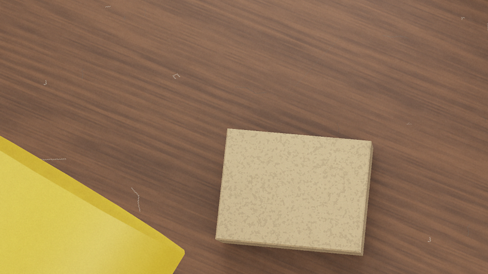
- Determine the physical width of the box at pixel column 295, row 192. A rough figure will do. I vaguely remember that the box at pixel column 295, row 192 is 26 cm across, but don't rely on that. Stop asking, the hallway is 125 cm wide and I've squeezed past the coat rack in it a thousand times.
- 8 cm
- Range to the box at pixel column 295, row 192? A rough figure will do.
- 65 cm
